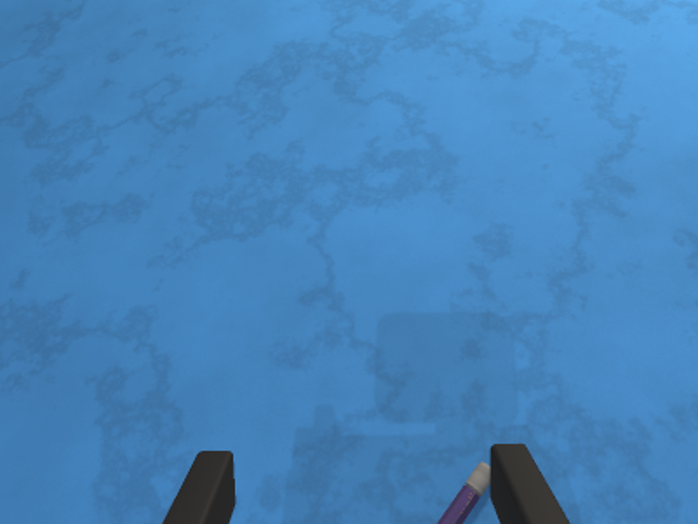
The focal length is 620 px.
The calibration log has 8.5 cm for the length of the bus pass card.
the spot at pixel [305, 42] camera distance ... 41.6 cm
